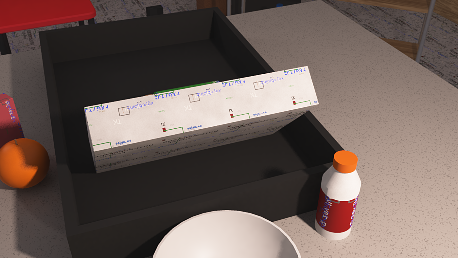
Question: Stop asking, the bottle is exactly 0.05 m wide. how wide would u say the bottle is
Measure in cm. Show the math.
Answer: Physical span = 5.0 cm (as stated)
So the width is 5.0 cm.
